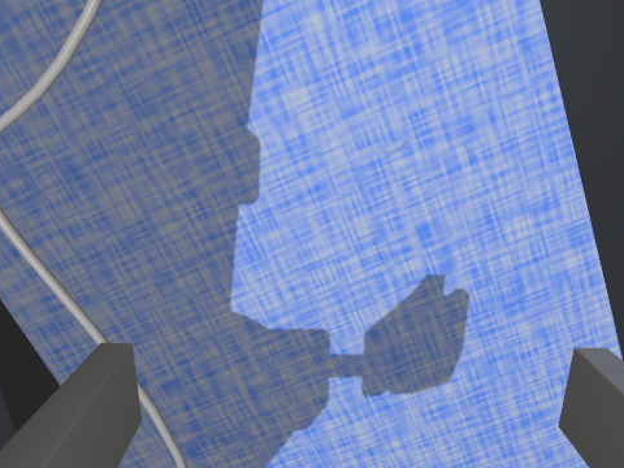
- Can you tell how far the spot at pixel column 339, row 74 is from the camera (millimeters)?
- 168mm
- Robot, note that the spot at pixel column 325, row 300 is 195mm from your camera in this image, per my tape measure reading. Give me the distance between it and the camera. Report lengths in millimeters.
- 195mm
